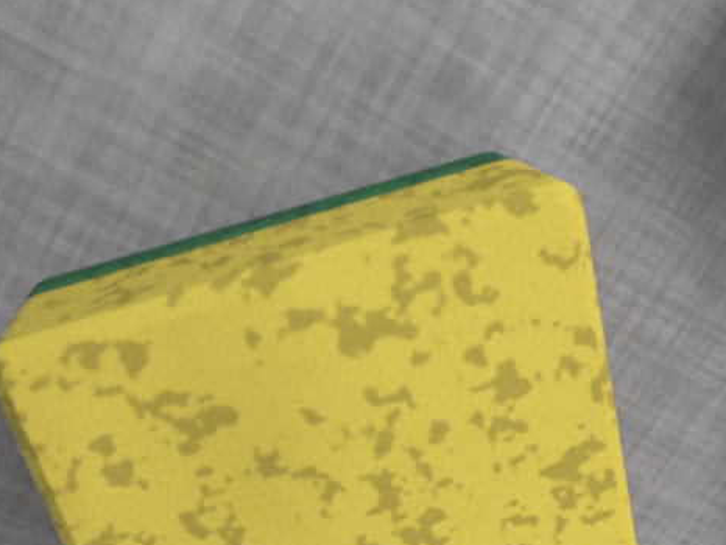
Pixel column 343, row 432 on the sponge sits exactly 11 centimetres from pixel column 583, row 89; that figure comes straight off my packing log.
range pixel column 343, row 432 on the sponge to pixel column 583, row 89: 11 centimetres
